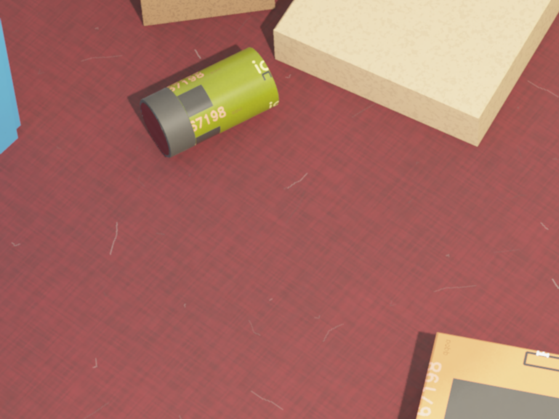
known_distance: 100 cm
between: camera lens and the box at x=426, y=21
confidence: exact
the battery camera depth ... 98 cm.
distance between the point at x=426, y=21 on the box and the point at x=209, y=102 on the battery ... 8 cm.
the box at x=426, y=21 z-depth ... 100 cm.
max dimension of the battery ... 5 cm.
